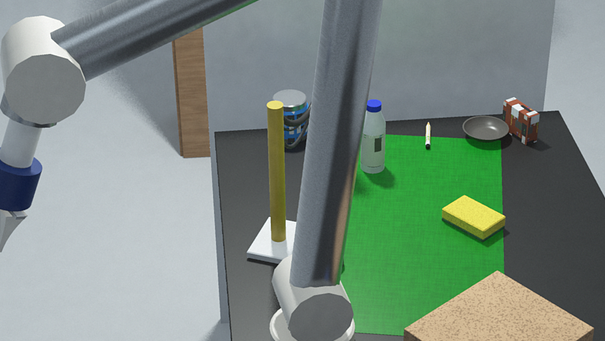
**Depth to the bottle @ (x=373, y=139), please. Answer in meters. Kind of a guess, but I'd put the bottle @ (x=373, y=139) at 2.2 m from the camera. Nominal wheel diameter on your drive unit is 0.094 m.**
2.49 m

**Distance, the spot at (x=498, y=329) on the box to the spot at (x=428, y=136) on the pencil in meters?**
0.67 m

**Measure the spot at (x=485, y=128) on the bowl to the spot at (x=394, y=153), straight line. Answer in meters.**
0.22 m

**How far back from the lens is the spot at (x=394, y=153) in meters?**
2.6 m

